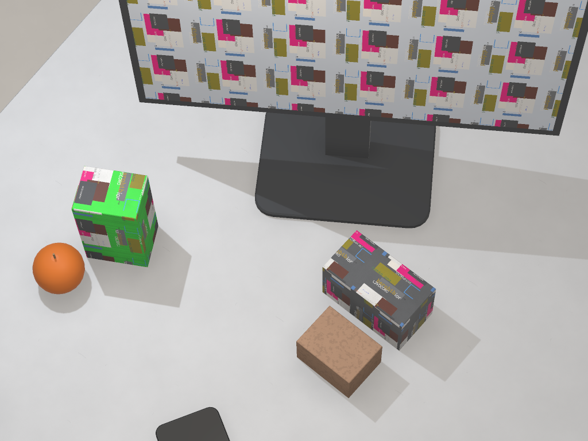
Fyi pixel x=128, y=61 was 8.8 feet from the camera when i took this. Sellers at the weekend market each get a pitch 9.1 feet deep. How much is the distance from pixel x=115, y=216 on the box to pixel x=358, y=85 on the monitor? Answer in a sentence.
I get 1.4 feet.
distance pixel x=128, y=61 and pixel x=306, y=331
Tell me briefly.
Straight line: 2.1 feet.
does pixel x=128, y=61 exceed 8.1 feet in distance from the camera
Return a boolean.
True
